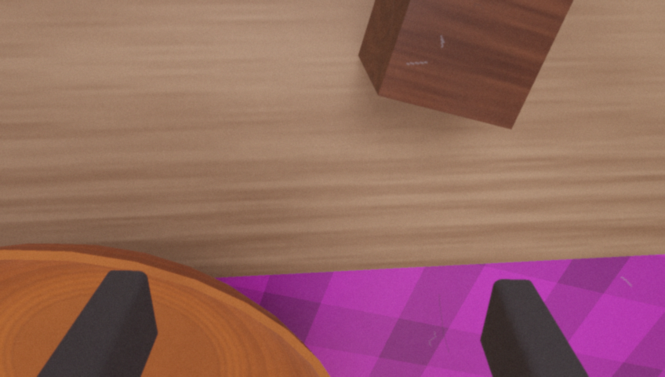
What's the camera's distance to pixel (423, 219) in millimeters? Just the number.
197
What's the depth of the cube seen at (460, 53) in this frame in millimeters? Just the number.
127
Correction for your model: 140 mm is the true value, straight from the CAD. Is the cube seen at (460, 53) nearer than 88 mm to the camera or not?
no
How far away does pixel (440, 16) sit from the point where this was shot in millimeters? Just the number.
135
